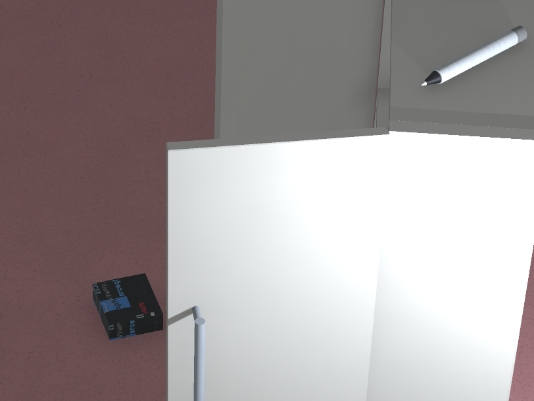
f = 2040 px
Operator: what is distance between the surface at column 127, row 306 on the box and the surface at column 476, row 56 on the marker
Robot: approx. 0.69m
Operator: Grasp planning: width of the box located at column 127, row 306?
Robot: approx. 0.08m
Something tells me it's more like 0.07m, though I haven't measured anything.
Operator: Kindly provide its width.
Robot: approx. 0.08m
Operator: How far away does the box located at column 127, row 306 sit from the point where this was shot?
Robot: approx. 2.58m
